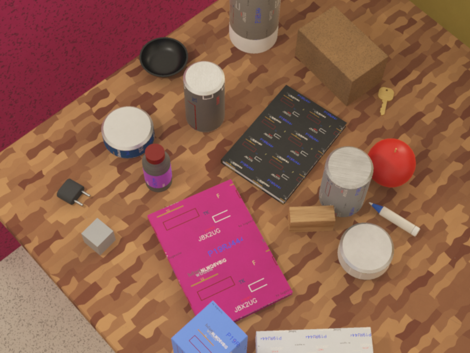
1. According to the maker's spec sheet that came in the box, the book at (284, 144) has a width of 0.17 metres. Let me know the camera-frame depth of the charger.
~1.77 metres
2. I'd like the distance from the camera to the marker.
~1.78 metres
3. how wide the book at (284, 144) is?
0.17 metres
